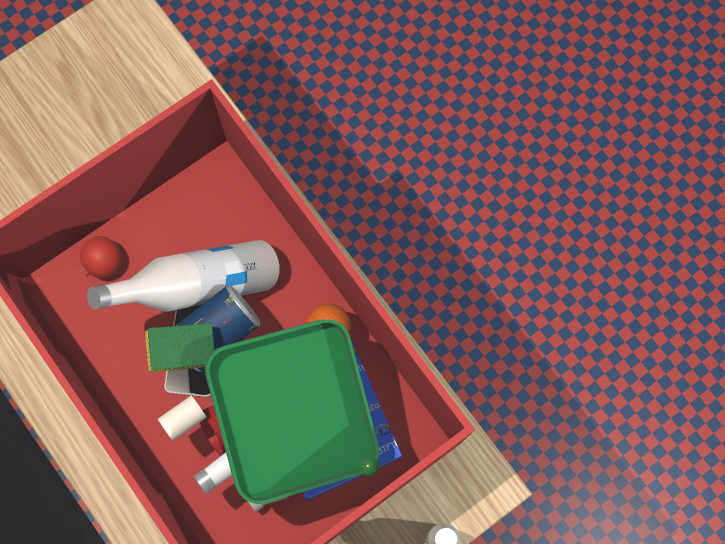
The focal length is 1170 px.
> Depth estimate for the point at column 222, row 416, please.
~1.58 m
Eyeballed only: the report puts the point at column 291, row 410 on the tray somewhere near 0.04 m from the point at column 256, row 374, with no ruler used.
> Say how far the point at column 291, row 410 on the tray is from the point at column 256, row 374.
~0.07 m
